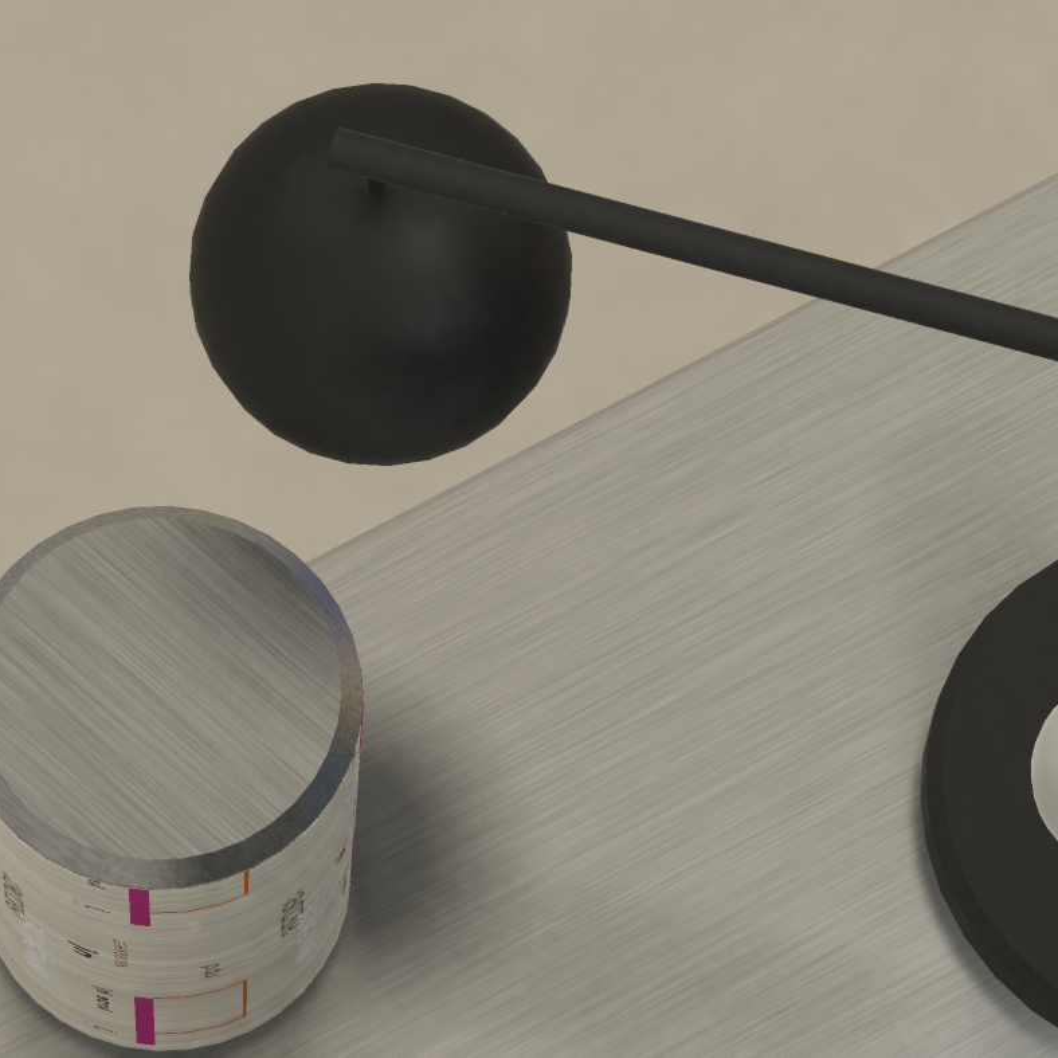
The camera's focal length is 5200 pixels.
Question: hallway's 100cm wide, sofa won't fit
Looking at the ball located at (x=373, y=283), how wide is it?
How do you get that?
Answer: Distance from the camera: about 90.4 cm
Endpoints: (189, 274), (571, 274)
Apparent size = 571 - 189 = 382 px
Actual size = distance from the camera * apparent size / focal length = 90.4 * 382 / 5200 = 6.6 cm
